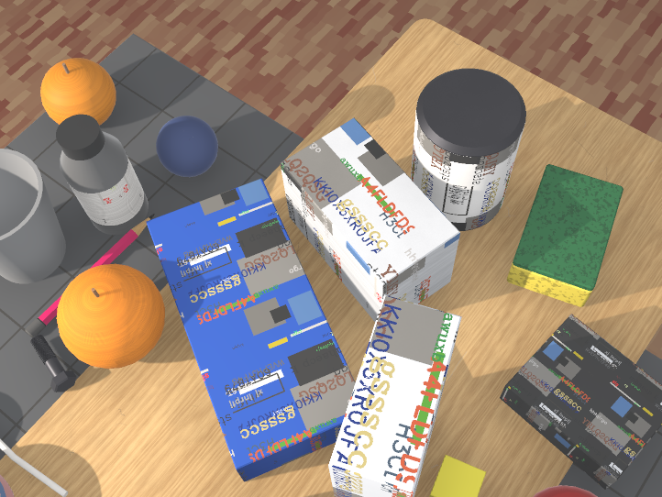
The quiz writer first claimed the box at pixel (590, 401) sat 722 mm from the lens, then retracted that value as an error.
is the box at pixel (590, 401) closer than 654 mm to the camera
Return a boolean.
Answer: true
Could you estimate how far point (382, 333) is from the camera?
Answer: approximately 395 mm
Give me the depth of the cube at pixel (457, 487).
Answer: approximately 508 mm
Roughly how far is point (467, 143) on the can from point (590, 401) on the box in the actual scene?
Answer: approximately 187 mm
